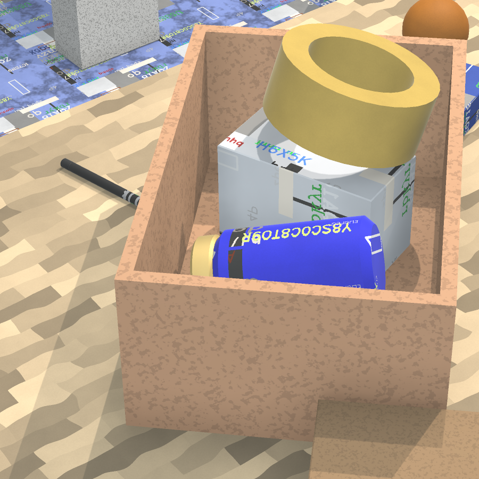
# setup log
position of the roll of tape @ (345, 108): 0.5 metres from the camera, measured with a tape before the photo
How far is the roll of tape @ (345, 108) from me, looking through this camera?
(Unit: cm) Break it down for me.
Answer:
Distance: about 50.0 cm (your figure)
So the depth is 50.0 cm.
